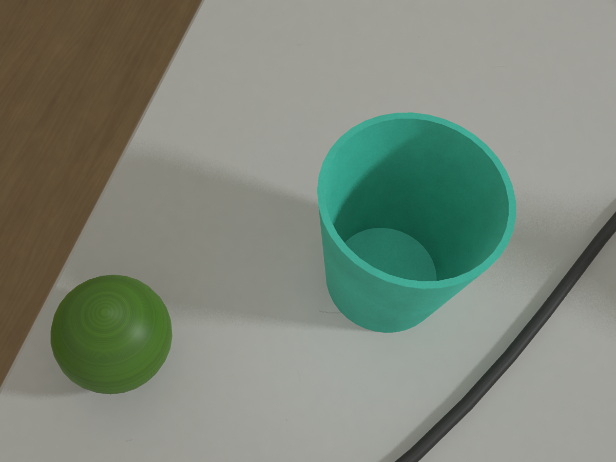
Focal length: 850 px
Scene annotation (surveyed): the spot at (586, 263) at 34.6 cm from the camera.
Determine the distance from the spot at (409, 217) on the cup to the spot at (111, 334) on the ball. roughly 12.7 cm
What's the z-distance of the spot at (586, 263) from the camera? 34.6 cm
